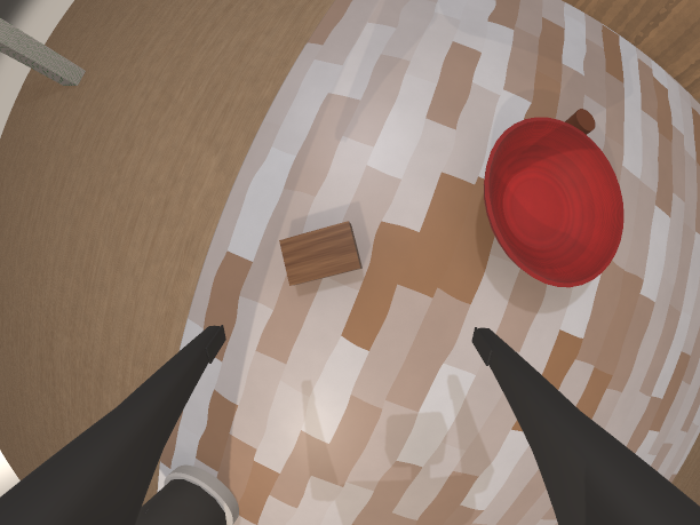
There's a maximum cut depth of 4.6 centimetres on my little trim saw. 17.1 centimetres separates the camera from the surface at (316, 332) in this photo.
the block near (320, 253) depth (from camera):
15.8 centimetres.
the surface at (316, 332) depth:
17.1 centimetres.
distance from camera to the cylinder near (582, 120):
13 centimetres.
